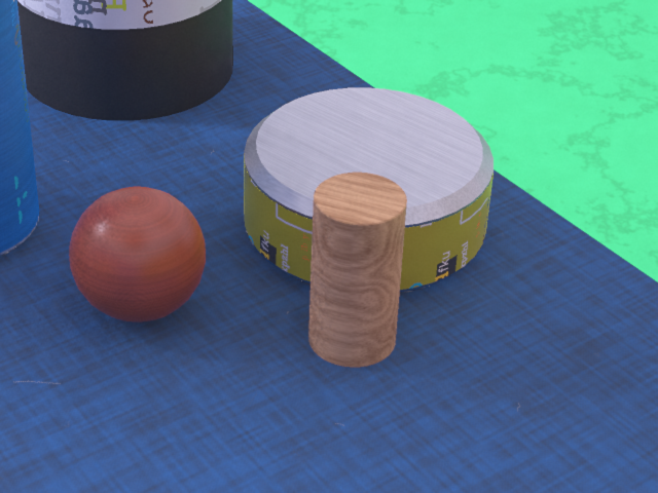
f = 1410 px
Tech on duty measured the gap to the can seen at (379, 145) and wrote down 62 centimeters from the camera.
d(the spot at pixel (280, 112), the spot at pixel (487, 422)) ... 18 centimeters
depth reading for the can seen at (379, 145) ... 62 centimeters
